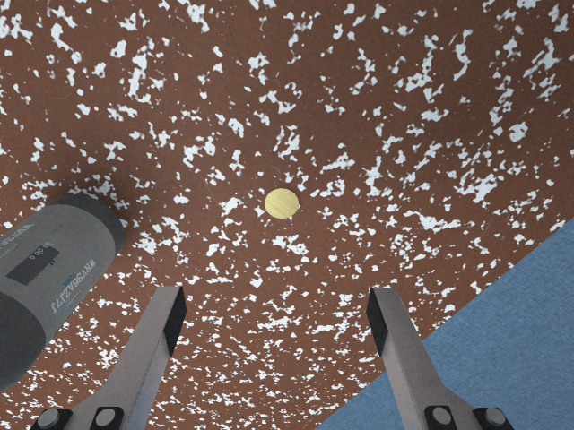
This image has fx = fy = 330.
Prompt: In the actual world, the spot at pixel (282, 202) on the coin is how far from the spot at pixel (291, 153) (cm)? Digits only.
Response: 3.4

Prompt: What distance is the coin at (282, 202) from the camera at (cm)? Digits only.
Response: 21.6

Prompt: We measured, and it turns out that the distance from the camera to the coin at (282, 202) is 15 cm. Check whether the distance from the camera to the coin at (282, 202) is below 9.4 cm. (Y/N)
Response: N

